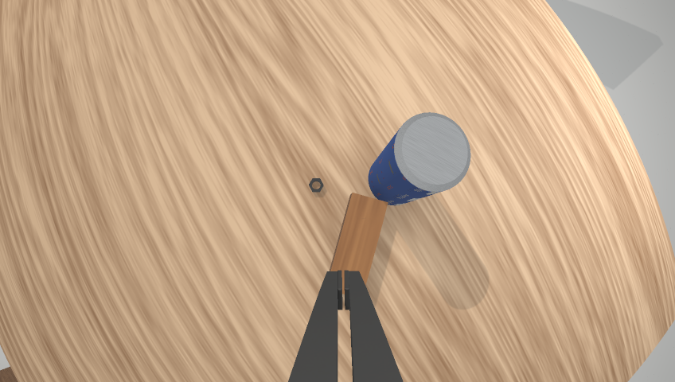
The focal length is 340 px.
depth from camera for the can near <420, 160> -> roughly 20.7 cm
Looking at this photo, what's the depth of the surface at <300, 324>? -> roughly 32.1 cm
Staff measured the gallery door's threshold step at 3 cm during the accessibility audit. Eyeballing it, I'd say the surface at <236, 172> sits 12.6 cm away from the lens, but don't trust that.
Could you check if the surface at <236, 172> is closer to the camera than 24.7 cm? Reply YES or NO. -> NO
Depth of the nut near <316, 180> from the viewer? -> roughly 33.1 cm
